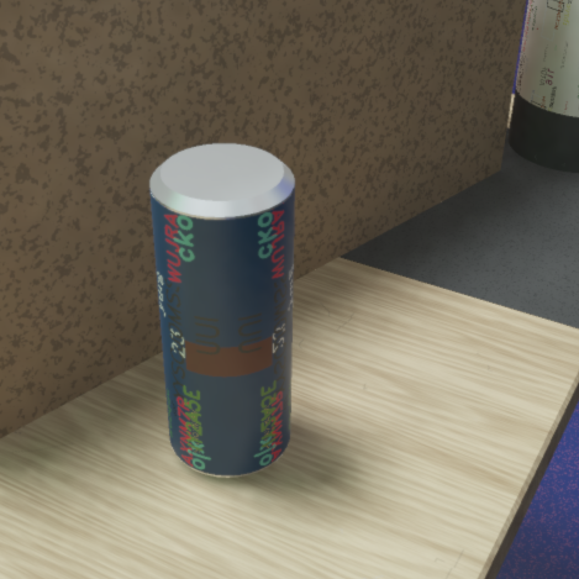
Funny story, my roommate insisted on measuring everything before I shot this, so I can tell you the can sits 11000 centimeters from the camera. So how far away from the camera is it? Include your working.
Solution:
11000 centimeters can't be right, so I'll go by the picture.
Actual size ≈ 5.1 cm
Edge pixels: (159, 310), (291, 310)
Apparent size = 291 − 159 = 132 px
Focal length ≈ 960 px
Depth = focal length × actual size ÷ apparent size = 960 × 5.1 ÷ 132 = 37.1 cm
